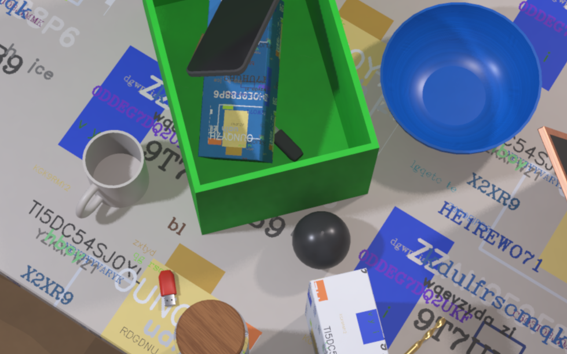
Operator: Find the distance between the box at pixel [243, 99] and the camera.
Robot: Roughly 1.57 meters.
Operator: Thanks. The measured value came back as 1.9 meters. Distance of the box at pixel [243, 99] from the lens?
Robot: 1.9 meters.
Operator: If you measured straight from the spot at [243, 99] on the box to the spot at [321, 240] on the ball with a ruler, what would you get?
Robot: Roughly 0.22 meters.
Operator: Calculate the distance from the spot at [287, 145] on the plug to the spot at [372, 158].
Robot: Roughly 0.19 meters.
